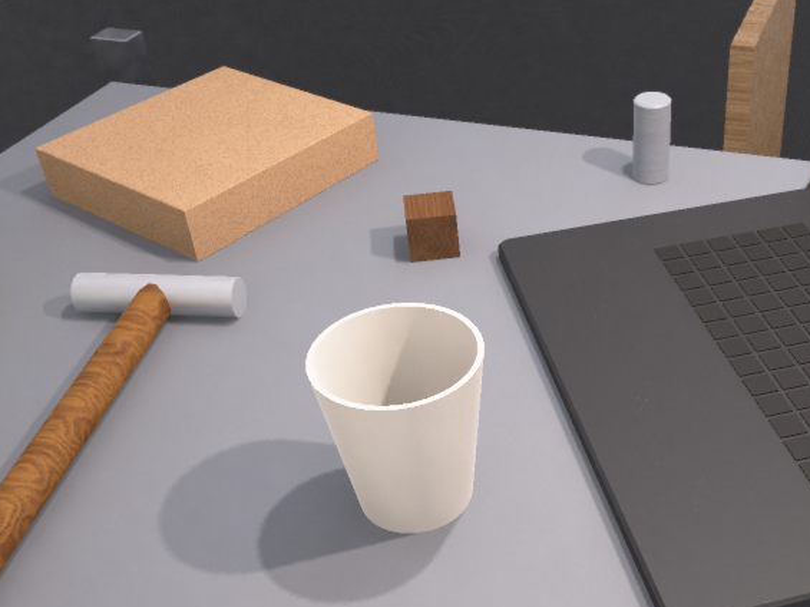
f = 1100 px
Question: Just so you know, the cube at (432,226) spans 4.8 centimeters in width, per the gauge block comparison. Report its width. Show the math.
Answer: Real size ≈ 4.8 cm (your figure)
So the width is 4.8 cm.
